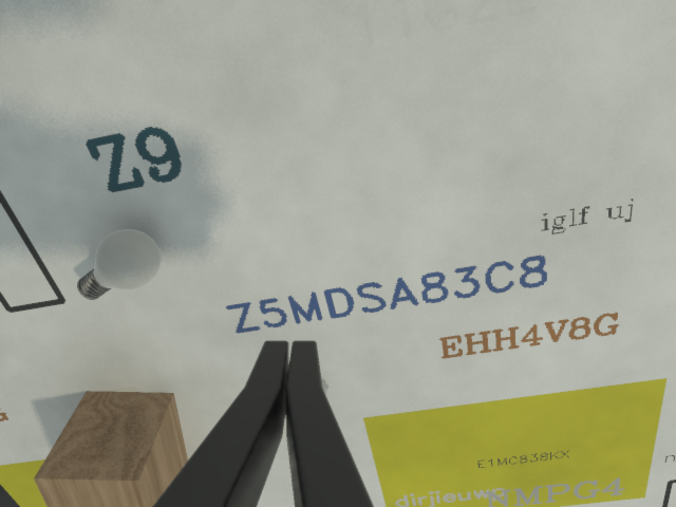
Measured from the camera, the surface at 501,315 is 25 centimetres away.
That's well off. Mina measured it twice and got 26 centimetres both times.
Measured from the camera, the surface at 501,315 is 26 centimetres away.
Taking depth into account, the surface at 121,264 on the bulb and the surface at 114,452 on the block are 11 centimetres apart.
